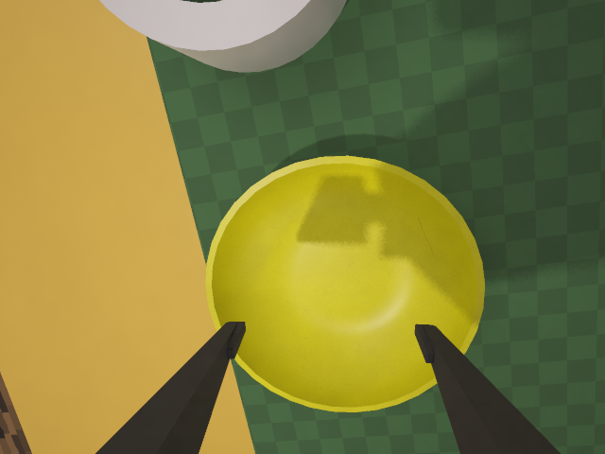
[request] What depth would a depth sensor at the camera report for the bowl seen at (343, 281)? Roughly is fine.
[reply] About 19 centimeters.
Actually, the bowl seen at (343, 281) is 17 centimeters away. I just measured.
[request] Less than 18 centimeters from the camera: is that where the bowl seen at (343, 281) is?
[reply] Yes.
